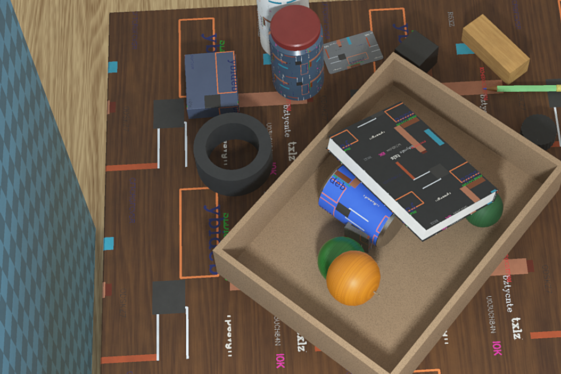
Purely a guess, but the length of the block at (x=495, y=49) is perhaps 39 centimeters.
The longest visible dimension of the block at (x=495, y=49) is 11 centimeters.
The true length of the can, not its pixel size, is 12 centimeters.
